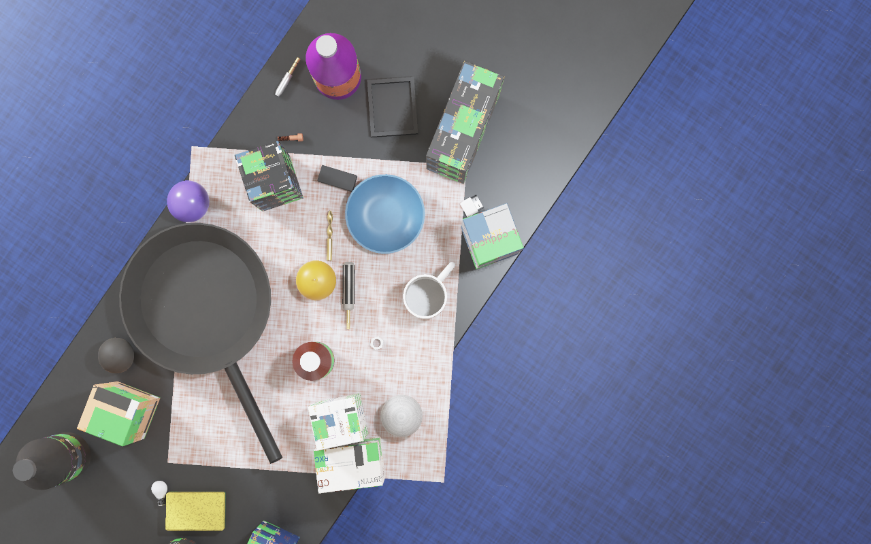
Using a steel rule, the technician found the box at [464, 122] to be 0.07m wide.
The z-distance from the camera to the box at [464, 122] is 2.79m.
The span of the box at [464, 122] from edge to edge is 0.07m.
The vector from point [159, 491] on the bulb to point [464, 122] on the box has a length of 0.81m.
